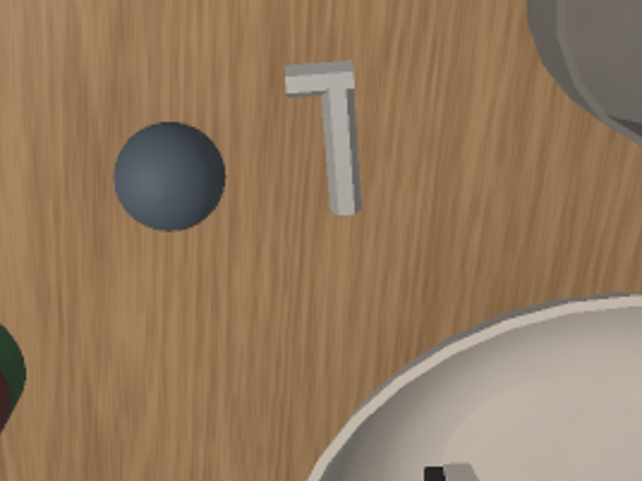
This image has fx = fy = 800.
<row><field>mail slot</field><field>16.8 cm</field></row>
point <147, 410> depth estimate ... 27 cm.
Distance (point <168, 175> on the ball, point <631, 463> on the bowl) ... 18.8 cm.
